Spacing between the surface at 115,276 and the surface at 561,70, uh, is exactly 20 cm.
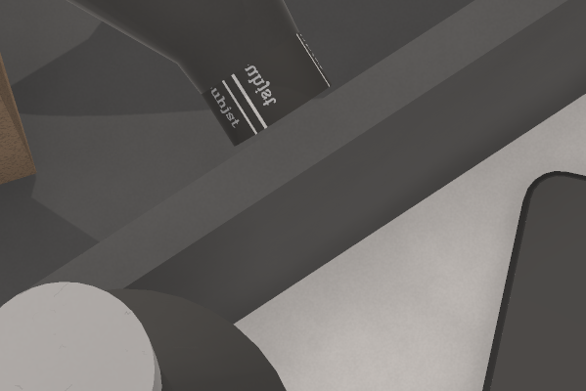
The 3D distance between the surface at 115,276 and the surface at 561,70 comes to 20 cm.
